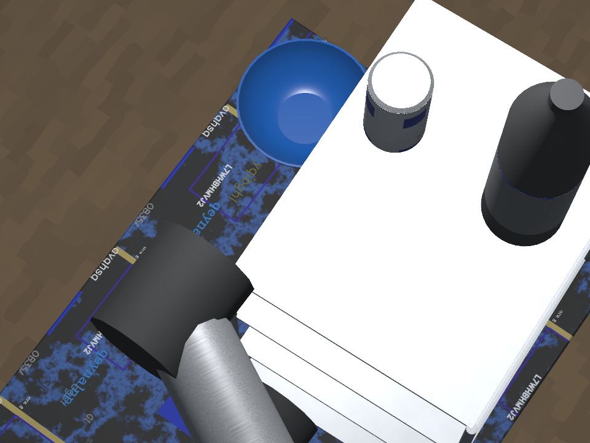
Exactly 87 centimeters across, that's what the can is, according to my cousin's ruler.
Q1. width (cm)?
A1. I think there's been a mix-up: it looks like 6 centimeters, not 87 centimeters.

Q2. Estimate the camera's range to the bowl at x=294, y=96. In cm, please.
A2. 241 centimeters

